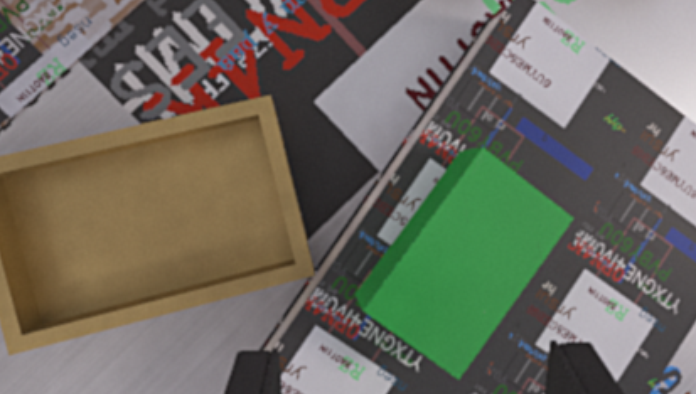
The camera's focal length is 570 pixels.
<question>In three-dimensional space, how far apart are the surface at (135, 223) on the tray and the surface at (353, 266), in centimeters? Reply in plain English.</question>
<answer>That's roughly 8.4 centimetres.</answer>
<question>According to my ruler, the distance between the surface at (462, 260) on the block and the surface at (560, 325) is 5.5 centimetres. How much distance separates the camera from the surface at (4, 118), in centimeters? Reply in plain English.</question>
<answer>The depth is 103.4 centimetres.</answer>
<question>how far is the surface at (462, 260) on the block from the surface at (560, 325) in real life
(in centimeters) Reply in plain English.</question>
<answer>You said it's 5.5 centimetres.</answer>
